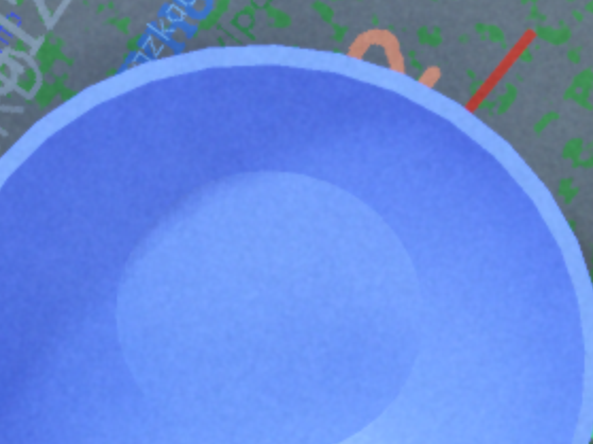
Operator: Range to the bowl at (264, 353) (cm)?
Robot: 22.4 cm.
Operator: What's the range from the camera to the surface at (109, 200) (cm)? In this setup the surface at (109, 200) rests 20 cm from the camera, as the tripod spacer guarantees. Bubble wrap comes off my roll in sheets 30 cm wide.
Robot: 20 cm.
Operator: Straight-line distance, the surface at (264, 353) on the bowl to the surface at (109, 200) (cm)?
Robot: 4.4 cm.
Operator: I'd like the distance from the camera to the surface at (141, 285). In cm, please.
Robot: 21.2 cm.
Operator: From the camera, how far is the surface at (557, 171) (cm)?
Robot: 20.8 cm.
